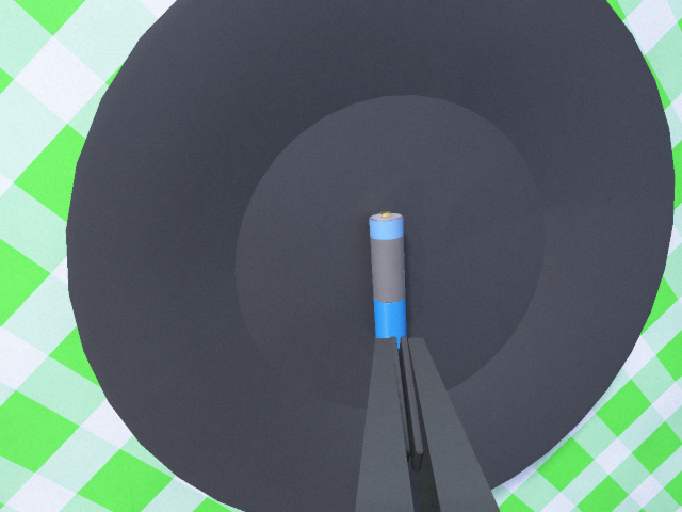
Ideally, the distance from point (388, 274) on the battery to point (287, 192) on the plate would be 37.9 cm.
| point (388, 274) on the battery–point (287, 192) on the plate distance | 4 cm. |
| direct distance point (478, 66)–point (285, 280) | 8.7 cm. |
